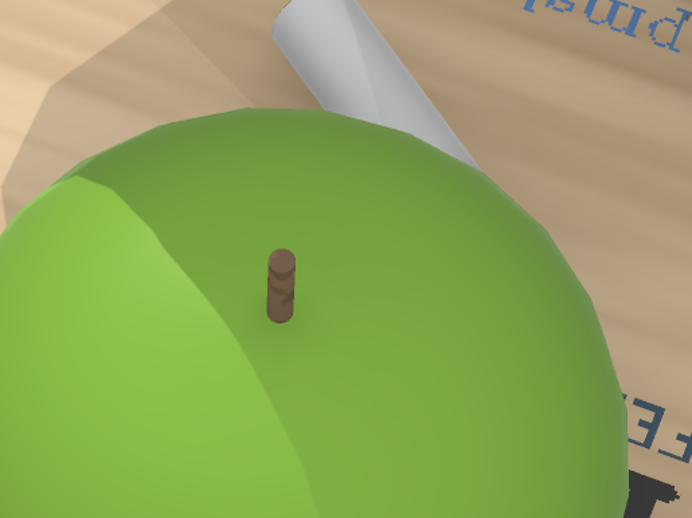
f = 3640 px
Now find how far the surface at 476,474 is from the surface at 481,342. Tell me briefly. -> My estimate is 1.3 cm.
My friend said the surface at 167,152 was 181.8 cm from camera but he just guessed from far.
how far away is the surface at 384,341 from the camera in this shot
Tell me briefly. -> Depth: 34 cm.
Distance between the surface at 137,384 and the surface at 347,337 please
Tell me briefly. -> The distance is about 2 cm.
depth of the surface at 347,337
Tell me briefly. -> Its depth is about 33.9 cm.
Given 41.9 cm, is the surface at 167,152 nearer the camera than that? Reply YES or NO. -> YES
